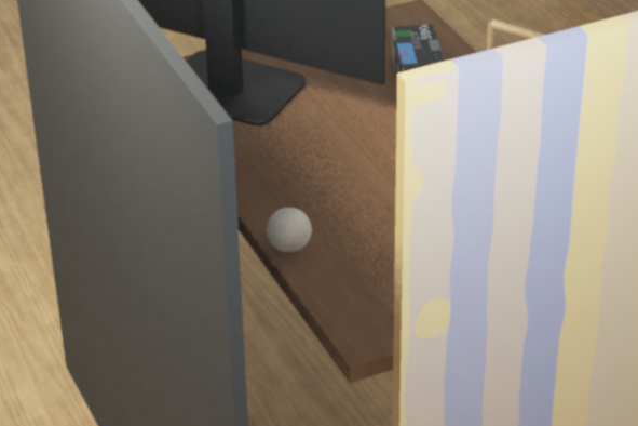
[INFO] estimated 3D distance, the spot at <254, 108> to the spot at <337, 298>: 0.51 meters
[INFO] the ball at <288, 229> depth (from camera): 2.61 meters
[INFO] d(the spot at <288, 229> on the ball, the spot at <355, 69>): 0.38 meters
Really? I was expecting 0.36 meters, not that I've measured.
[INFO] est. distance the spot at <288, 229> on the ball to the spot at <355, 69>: 0.38 meters
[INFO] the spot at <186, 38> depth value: 4.39 meters
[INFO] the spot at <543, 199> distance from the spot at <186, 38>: 2.34 meters
